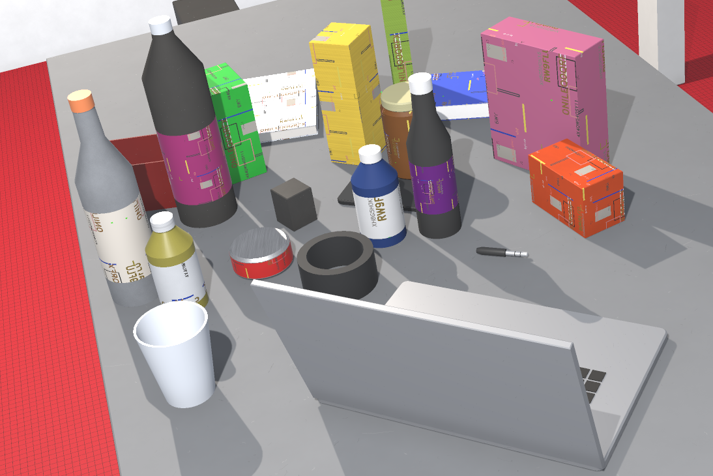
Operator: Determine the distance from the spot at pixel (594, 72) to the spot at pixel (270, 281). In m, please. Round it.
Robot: 0.5 m
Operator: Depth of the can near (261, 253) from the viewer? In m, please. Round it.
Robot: 1.6 m
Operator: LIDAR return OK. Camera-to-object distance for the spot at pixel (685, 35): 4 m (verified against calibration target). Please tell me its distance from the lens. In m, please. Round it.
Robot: 4 m
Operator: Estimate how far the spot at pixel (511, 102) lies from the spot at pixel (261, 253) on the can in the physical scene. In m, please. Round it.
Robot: 0.4 m
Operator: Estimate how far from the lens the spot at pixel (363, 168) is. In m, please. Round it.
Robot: 1.5 m
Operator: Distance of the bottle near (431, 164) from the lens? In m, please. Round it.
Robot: 1.5 m
